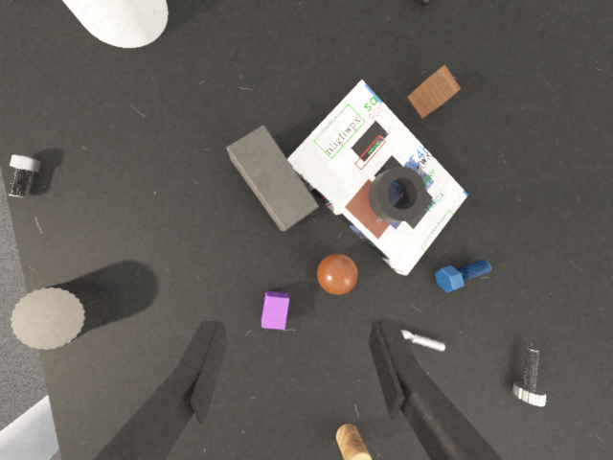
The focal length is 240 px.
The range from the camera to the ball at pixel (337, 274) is 0.214 m.
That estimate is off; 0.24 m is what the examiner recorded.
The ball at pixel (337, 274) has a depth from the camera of 0.24 m.
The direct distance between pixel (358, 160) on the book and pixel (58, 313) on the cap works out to 0.319 m.
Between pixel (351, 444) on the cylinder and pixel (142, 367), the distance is 0.239 m.
